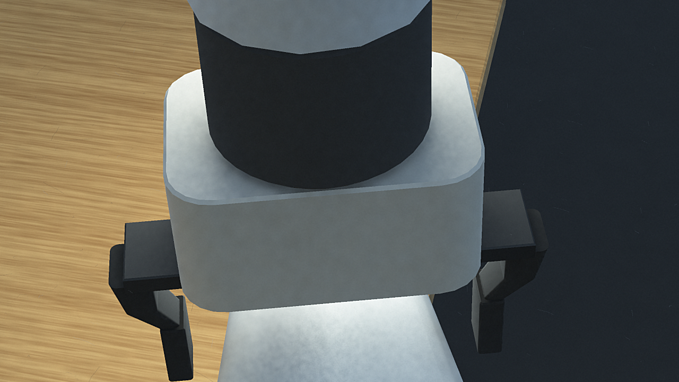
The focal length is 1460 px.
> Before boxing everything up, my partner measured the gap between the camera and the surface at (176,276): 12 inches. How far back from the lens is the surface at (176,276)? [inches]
That's 12 inches.
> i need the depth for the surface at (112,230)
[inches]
Depth: 31 inches.
